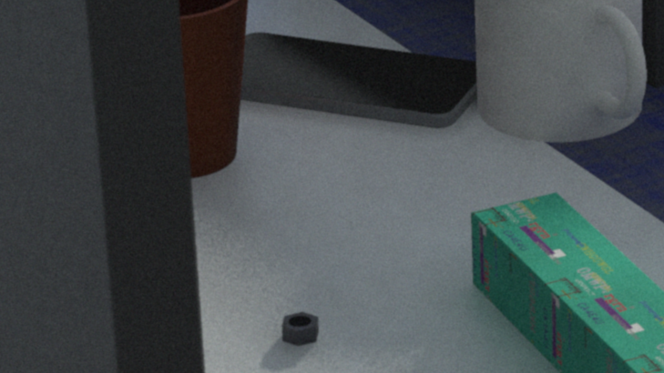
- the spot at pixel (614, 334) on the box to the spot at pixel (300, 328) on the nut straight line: 0.16 metres.
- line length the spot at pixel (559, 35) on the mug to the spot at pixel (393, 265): 0.17 metres.
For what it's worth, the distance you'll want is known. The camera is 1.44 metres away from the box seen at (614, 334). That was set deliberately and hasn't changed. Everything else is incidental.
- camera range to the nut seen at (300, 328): 1.52 metres.
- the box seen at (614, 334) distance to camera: 1.44 metres.
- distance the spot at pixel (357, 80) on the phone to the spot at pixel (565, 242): 0.27 metres.
